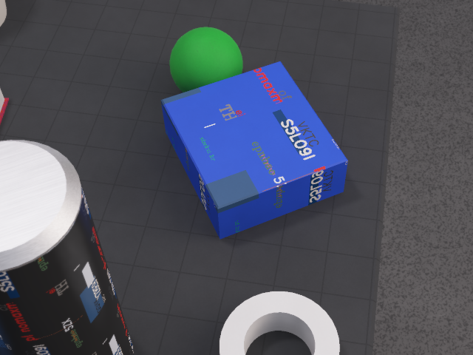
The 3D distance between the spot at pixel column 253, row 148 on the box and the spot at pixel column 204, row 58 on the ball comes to 6.4 centimetres.
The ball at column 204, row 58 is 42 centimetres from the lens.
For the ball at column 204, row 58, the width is 4 centimetres.
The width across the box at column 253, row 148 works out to 7.8 centimetres.
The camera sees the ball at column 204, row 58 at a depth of 42 centimetres.
